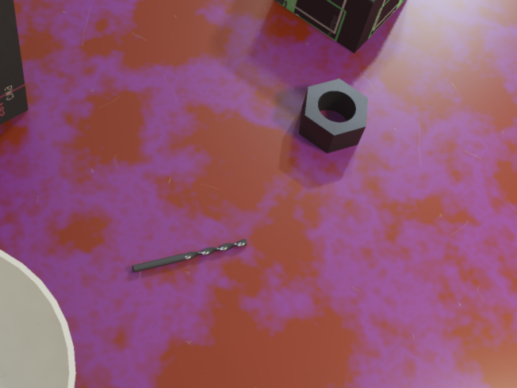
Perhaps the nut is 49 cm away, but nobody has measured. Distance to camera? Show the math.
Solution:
True span ~ 4.0 cm
Endpoints: (302, 112), (365, 120)
Span in pixels = sqrt((365 - 302)**2 + (120 - 112)**2) = 64 px
Focal length ~ 870 px
Depth = focal length * true span / span in pixels = 870 * 4.0 / 64 = 54.4 cm
